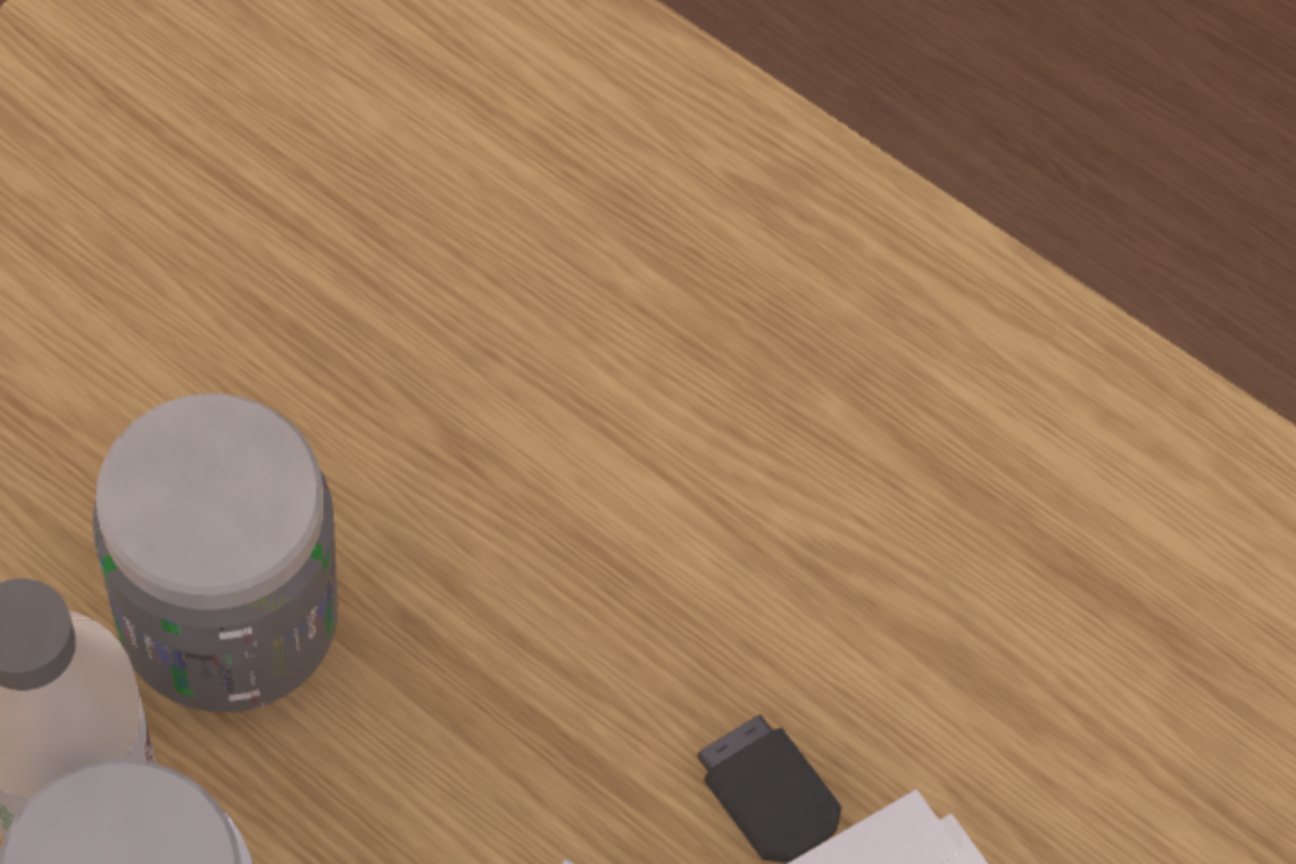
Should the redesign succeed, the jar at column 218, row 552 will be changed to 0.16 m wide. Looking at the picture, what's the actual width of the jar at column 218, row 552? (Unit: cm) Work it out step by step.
Depth ≈ 78.6 cm
Edge pixels: (98, 558), (335, 547)
Size in the image = sqrt((335 - 98)^2 + (558 - 547)^2) = 237 px
Focal length ≈ 2390 px
Physical size = depth * size in the image / focal length = 78.6 * 237 / 2390 = 7.8 cm
